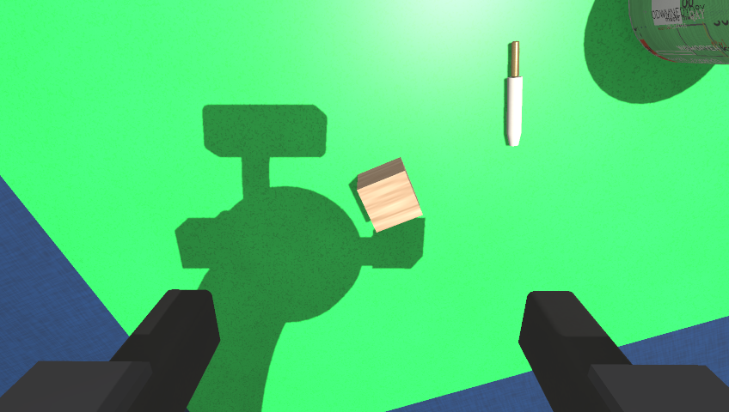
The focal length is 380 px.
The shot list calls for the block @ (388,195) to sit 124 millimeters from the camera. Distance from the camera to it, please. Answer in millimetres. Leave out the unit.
208
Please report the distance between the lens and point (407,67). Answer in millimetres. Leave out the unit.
209
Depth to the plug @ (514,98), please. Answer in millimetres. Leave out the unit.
207
